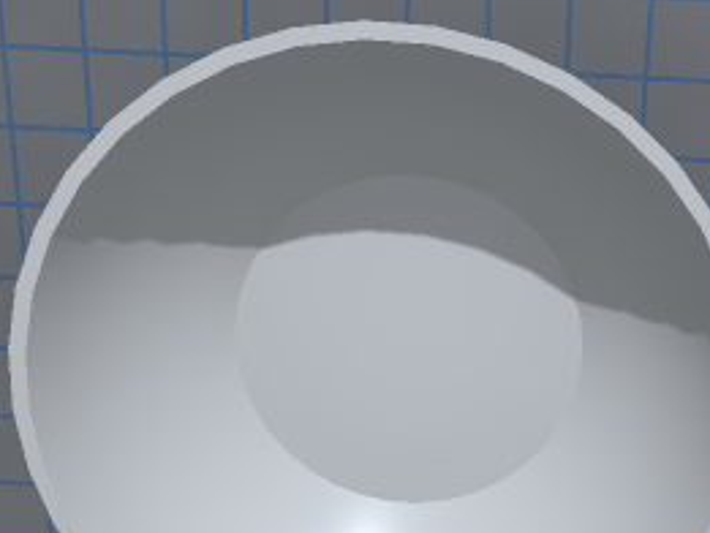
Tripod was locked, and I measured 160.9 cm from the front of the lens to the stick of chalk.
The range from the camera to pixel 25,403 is 21.6 cm.
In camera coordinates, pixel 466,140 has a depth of 21.5 cm.
